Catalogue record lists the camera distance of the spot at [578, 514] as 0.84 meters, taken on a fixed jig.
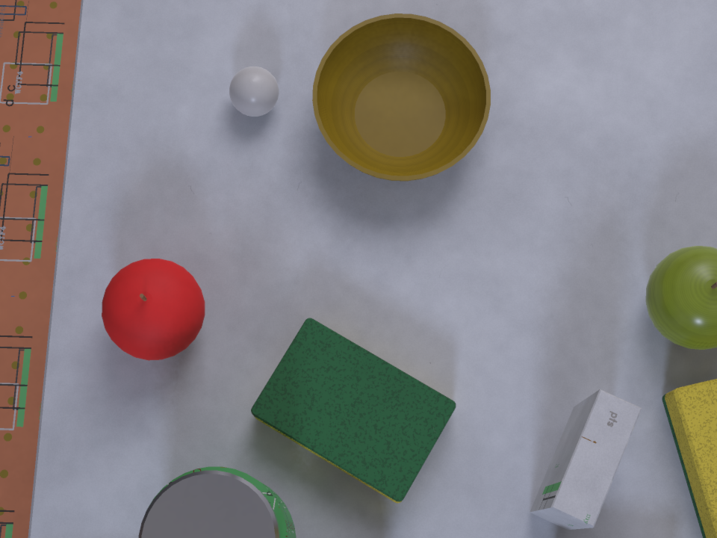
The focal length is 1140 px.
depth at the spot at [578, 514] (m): 0.84
